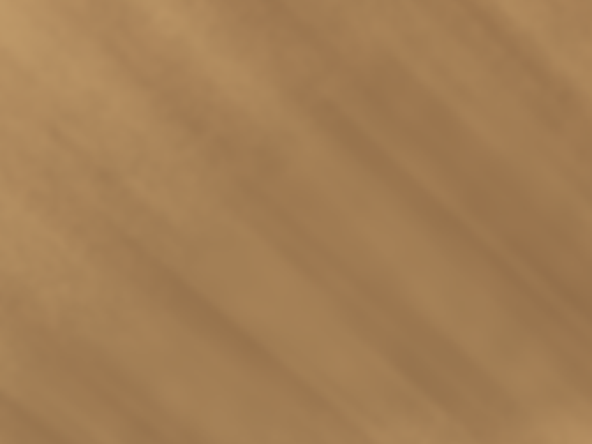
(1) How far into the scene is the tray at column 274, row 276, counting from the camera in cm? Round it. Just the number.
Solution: 13
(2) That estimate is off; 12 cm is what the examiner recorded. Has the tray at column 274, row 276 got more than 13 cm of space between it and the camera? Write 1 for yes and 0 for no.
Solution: 0
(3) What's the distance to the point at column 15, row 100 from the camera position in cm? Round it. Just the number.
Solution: 12
